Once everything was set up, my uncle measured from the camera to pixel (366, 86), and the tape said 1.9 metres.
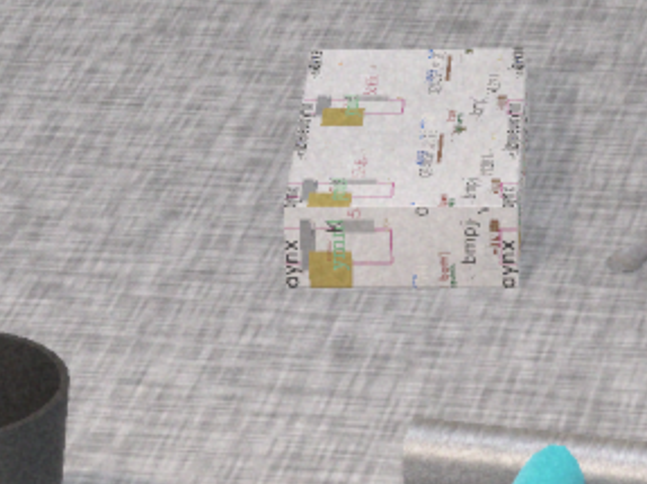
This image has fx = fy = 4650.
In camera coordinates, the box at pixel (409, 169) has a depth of 1.82 metres.
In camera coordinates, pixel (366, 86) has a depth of 1.9 metres.
